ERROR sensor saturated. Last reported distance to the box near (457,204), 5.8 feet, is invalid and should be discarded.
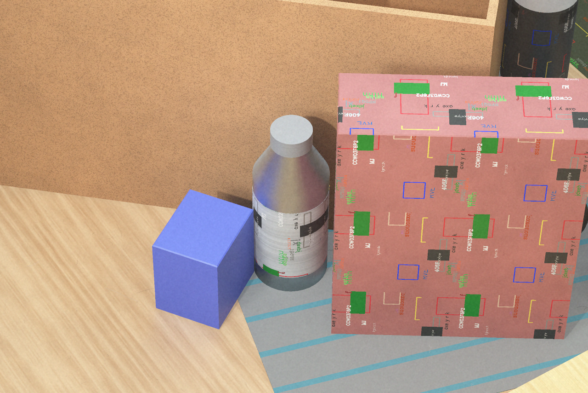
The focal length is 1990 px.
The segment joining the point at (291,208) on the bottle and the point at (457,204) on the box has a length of 0.4 feet.
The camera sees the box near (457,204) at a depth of 4.4 feet.
